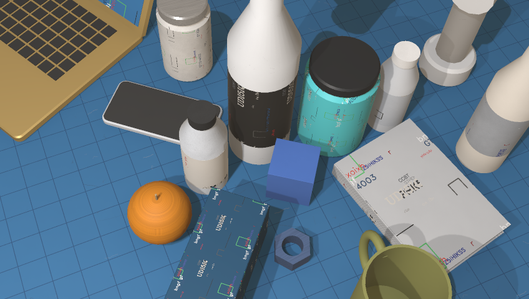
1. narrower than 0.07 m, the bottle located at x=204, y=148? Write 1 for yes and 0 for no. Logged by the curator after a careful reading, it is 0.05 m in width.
1.
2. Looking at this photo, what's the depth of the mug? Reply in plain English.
The depth of the mug is 0.67 m.
